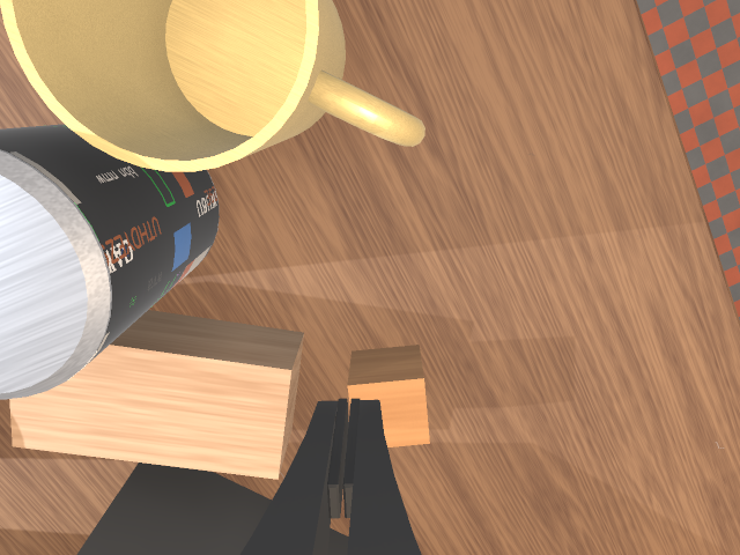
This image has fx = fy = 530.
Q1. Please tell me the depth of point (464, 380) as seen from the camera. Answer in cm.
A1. 27.4 cm

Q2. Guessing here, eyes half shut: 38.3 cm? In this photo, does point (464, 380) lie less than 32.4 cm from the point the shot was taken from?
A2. yes

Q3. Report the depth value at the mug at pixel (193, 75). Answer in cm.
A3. 22.7 cm

